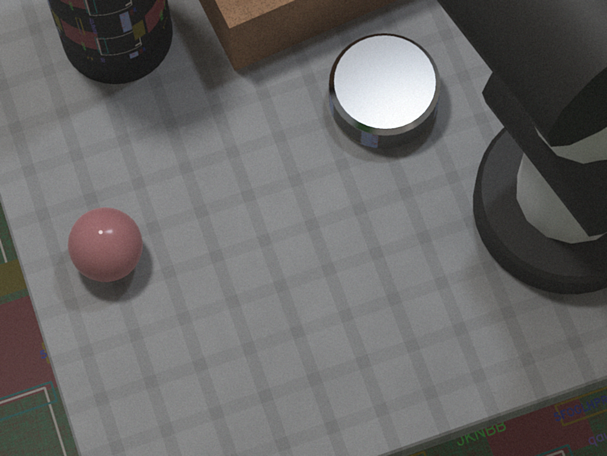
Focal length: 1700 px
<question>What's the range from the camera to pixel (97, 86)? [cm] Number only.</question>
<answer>133</answer>
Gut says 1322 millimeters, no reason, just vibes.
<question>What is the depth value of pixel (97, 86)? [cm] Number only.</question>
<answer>133</answer>
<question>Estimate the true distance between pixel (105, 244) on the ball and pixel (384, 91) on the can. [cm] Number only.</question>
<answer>24.2</answer>
